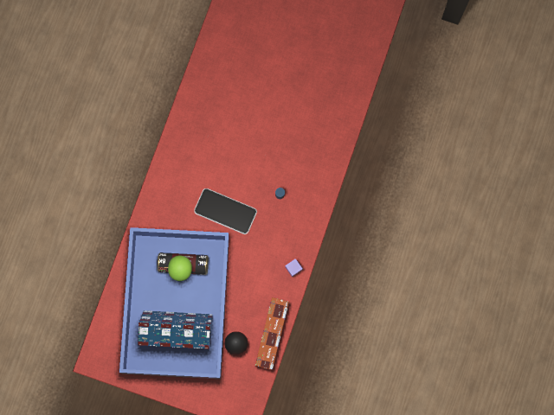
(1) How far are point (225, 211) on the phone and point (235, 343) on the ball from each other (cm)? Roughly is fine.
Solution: 37
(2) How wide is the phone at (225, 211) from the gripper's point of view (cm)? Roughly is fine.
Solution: 8
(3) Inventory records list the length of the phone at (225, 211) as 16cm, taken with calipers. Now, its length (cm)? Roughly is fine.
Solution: 16
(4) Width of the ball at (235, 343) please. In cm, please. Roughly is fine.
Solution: 6
